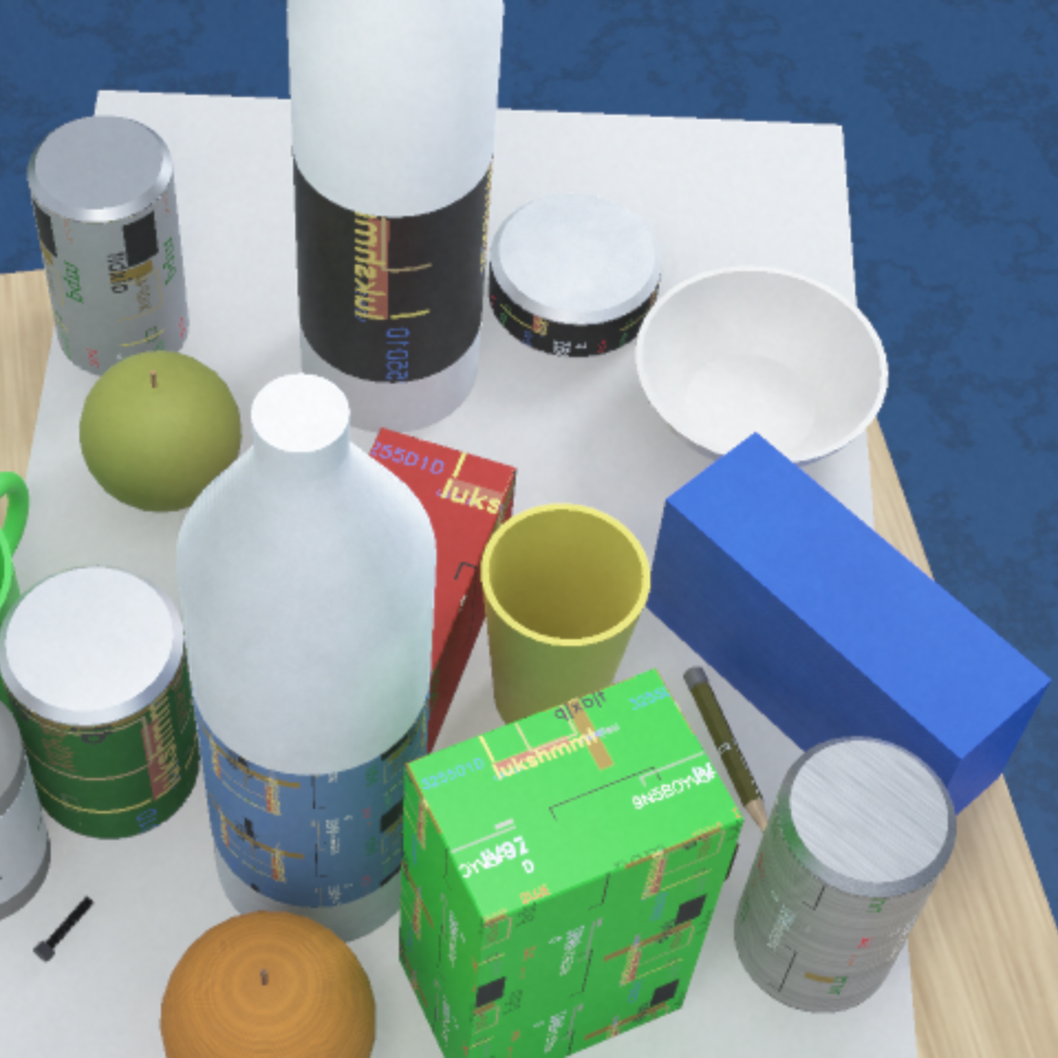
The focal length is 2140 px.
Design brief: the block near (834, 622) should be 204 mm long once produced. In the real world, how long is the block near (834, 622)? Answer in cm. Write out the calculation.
Distance from the camera ≈ 90.8 cm
Endpoints: (668, 497), (999, 775)
Size in pixels = √((999 - 668)² + (775 - 497)²) = 432 px
True size = distance from the camera · size in pixels / focal length = 90.8 · 432 / 2140 = 18.3 cm
